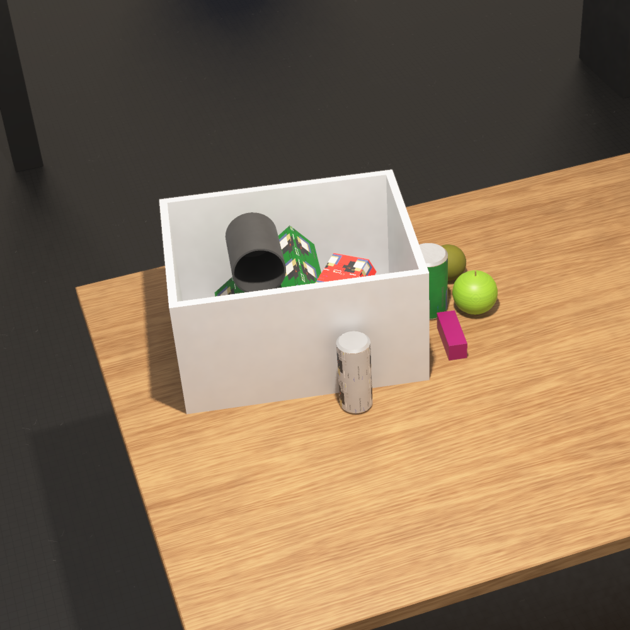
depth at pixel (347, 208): 2.25 meters
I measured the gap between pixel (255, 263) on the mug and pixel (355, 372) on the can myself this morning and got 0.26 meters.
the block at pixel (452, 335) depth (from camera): 2.19 meters
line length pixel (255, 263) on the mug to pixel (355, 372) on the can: 0.26 meters
